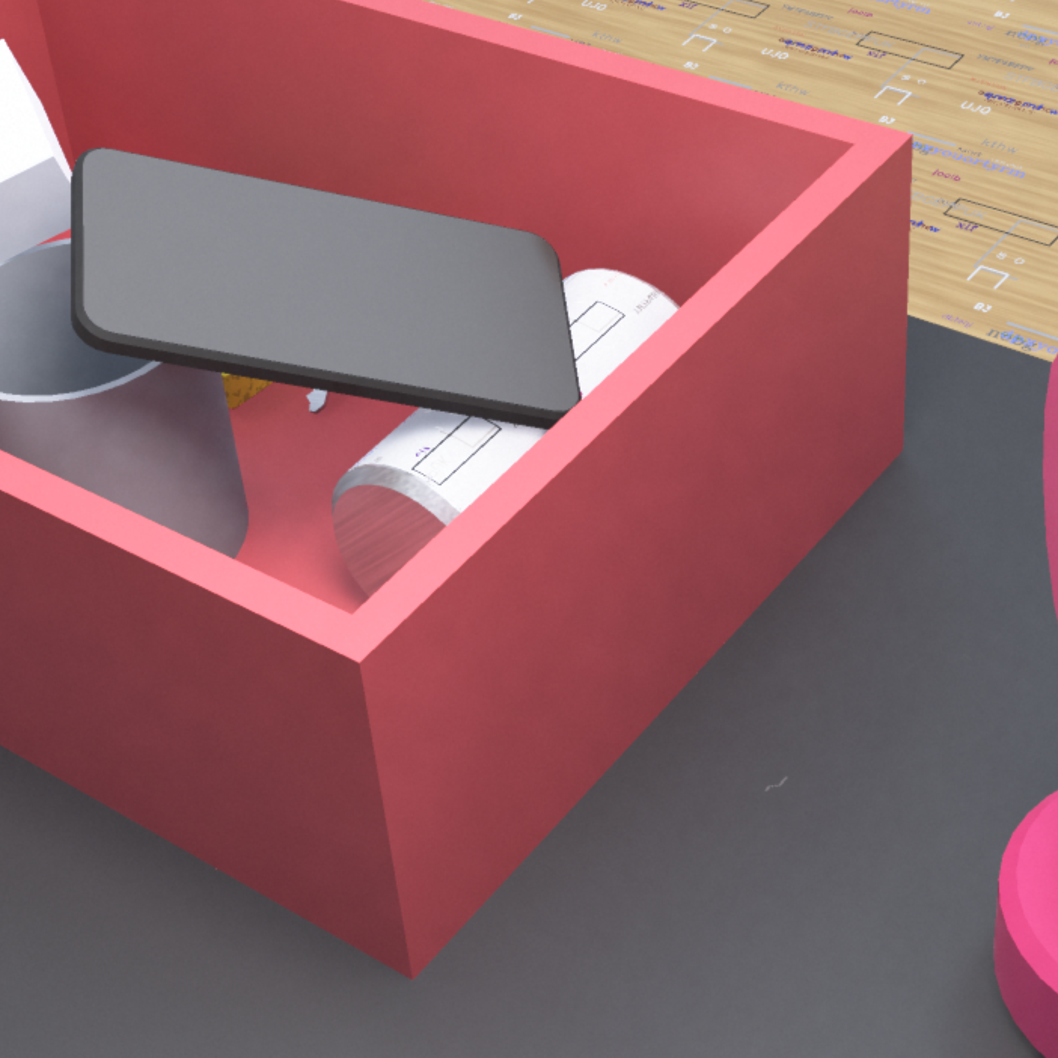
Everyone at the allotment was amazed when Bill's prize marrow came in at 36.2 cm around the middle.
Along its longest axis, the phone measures 15.6 cm.
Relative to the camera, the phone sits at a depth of 70.9 cm.
